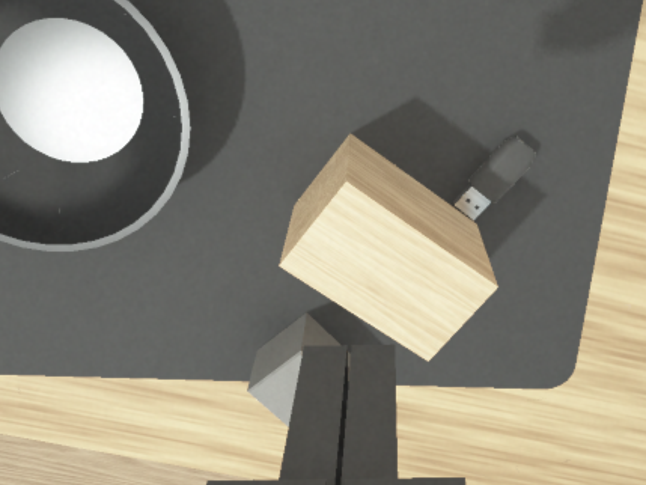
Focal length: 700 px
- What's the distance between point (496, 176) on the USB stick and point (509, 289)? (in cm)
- 6.3 cm
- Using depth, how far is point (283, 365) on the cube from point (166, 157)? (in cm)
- 10.4 cm
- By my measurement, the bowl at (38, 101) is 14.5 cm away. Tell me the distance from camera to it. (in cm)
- 14.5 cm
